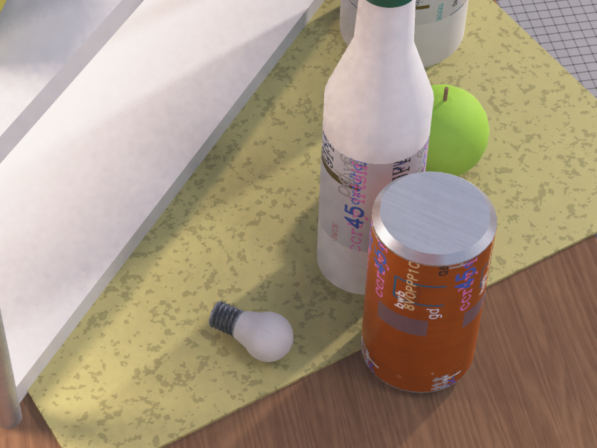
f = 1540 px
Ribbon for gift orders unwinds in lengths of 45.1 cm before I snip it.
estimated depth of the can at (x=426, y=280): 80.3 cm
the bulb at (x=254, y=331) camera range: 87.8 cm
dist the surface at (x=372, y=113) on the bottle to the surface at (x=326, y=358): 15.9 cm
